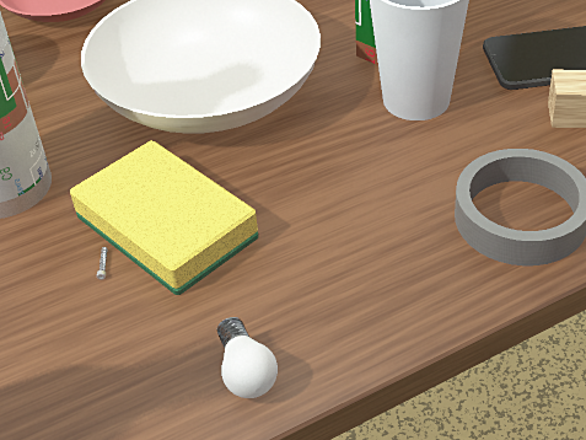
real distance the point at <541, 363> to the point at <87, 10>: 98 cm.
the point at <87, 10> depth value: 88.3 cm.
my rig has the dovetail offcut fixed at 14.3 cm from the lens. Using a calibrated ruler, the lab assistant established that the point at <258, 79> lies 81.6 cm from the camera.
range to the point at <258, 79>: 81.6 cm.
